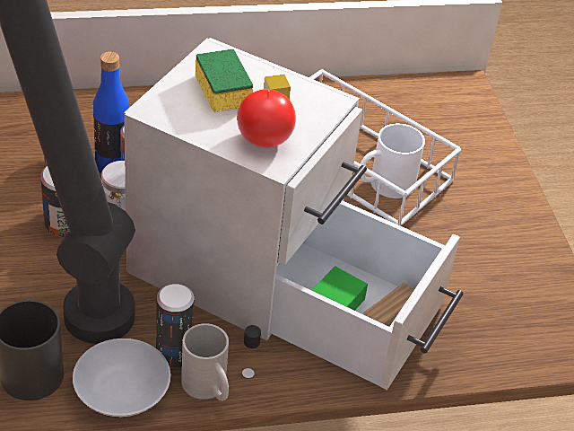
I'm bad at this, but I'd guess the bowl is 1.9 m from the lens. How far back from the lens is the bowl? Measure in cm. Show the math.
Actual size ≈ 13.8 cm
Edge pixels: (73, 377), (169, 377)
Size in the image = 169 − 73 = 96 px
Focal length ≈ 1180 px
Distance = focal length × actual size ÷ size in the image = 1180 × 13.8 ÷ 96 = 169.6 cm
